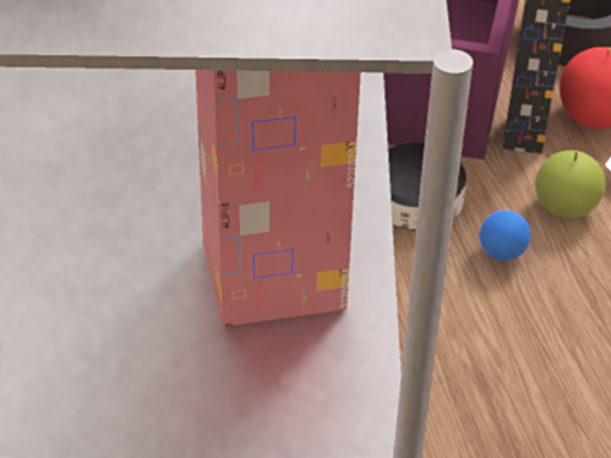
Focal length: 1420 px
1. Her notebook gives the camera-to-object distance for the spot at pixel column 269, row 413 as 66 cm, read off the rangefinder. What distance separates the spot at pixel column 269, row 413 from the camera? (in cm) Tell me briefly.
The camera is separated from the spot at pixel column 269, row 413 by 66 cm.
